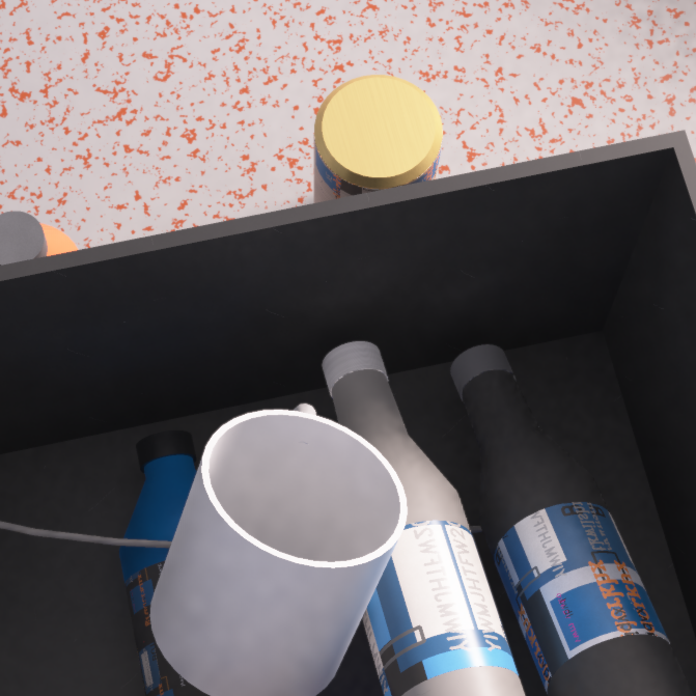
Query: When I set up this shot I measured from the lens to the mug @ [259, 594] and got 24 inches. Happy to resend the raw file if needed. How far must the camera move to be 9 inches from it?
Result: It works out to 15 inches.
